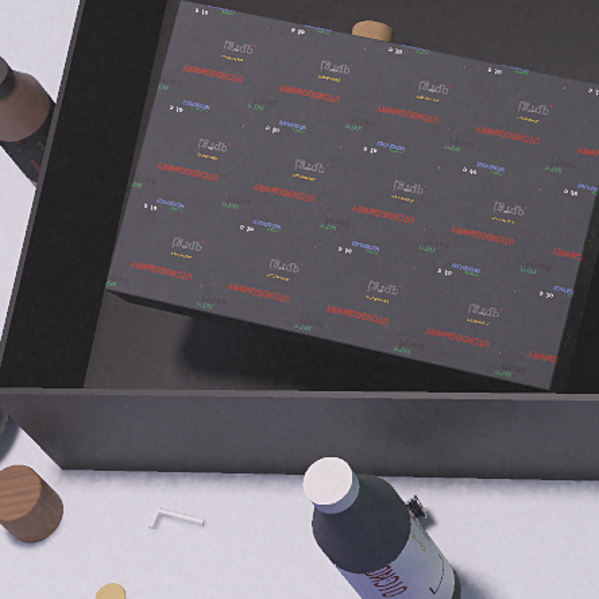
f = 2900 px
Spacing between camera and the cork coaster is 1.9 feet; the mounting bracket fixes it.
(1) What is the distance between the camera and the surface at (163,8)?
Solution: Roughly 6.9 feet.
